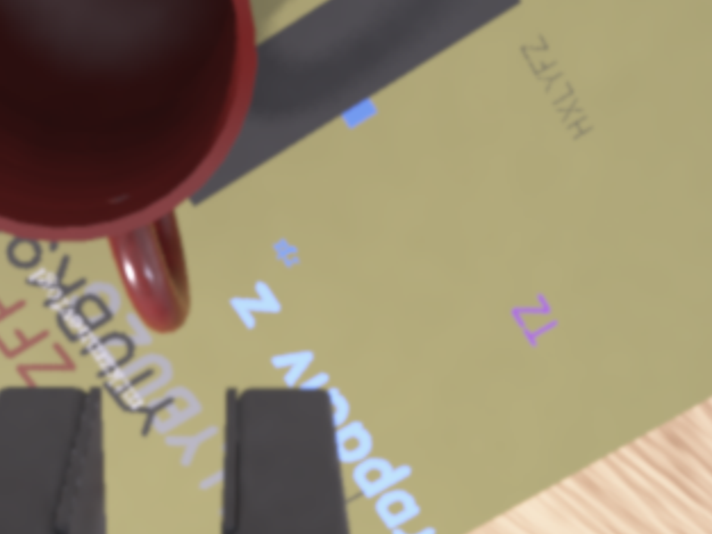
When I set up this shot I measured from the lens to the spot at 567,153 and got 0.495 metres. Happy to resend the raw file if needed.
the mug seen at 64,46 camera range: 0.456 metres
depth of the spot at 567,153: 0.495 metres
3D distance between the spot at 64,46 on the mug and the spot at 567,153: 0.184 metres
